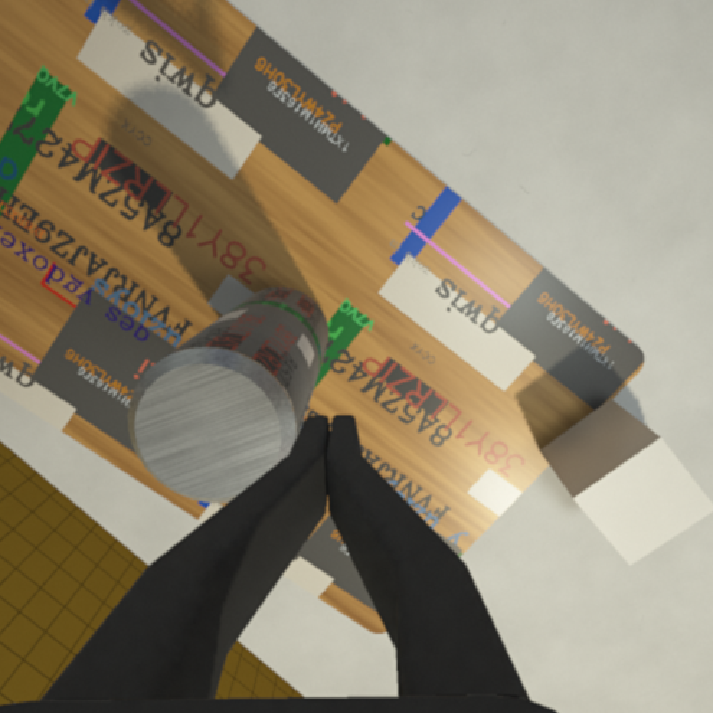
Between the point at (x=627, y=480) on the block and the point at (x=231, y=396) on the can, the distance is 20 cm.
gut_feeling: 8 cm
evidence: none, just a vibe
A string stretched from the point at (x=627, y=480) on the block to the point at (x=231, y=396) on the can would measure 20 cm.
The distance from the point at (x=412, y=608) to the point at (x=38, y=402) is 31 cm.
